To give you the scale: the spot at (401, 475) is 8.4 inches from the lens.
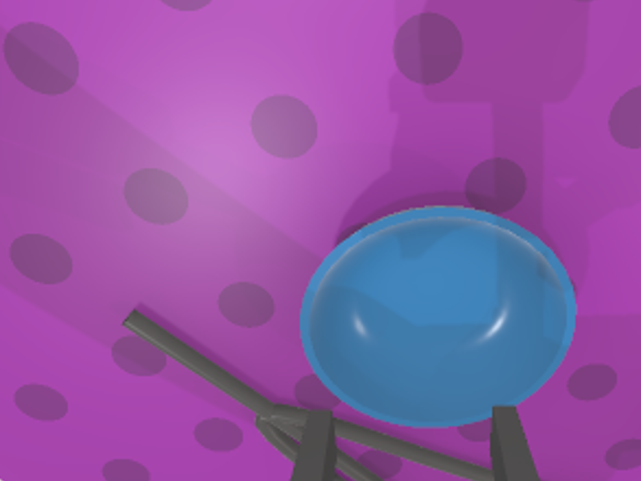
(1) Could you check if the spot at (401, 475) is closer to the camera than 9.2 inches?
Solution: Yes.
